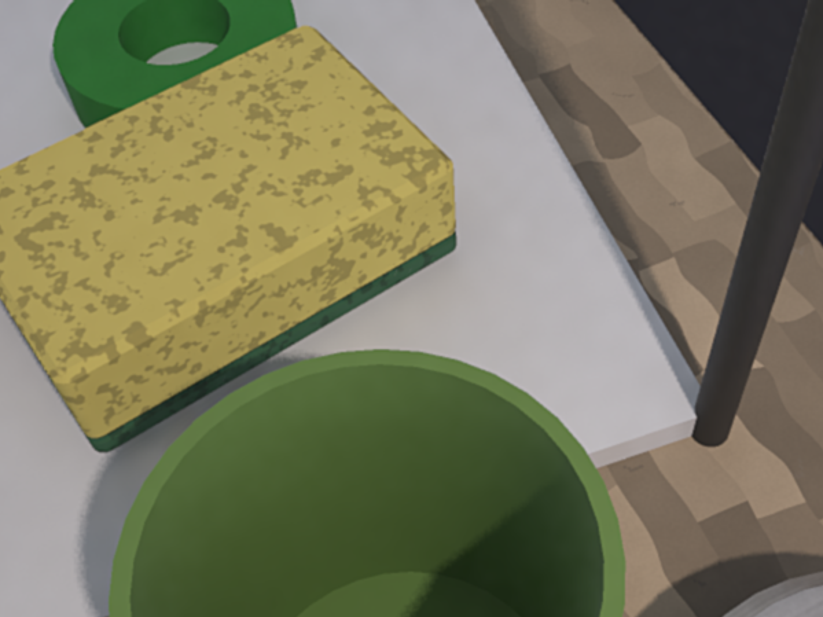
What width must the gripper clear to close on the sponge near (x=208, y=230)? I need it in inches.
2.8
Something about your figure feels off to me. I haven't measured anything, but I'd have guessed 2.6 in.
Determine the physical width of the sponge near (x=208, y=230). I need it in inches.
2.8
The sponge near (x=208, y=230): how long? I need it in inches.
4.1
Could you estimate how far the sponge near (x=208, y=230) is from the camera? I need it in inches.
10
